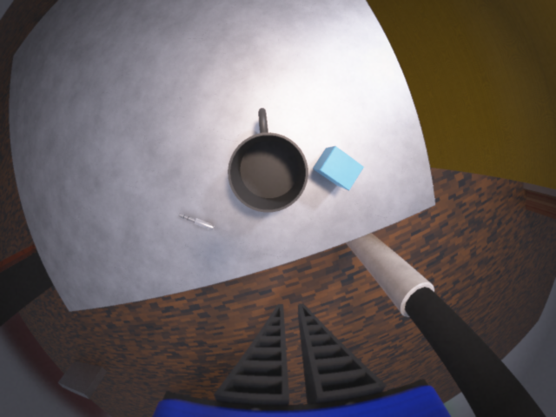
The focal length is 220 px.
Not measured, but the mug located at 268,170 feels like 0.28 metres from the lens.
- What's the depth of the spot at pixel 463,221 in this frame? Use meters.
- 1.06 metres
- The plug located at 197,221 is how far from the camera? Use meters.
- 0.323 metres
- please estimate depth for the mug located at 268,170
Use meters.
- 0.314 metres
